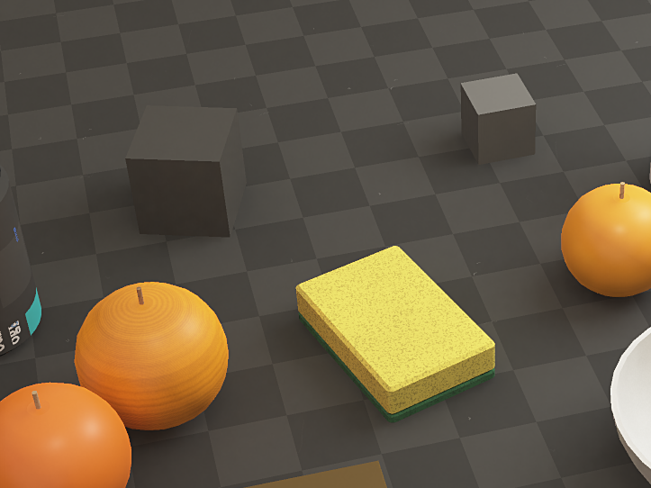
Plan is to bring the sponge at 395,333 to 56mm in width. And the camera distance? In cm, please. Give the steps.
True size ≈ 7.3 cm
Opposite edges: (346, 374), (441, 291)
Apparent size = √((441 − 346)² + (374 − 291)²) = 126 px
Focal length ≈ 1580 px
Distance from the camera = focal length × true size ÷ apparent size = 1580 × 7.3 ÷ 126 = 91.5 cm
